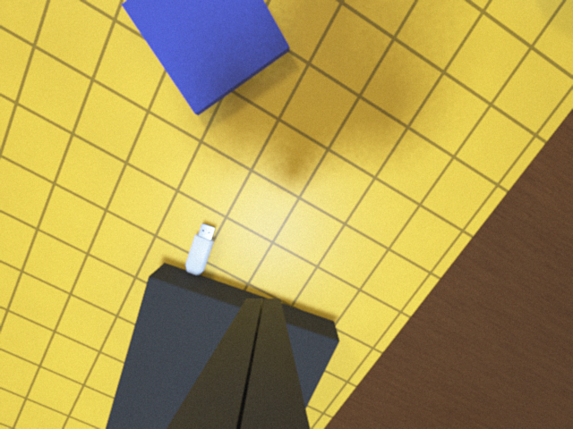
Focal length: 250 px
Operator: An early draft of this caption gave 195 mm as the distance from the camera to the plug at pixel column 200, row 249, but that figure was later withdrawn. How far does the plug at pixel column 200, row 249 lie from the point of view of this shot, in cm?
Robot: Approx. 22.5 cm
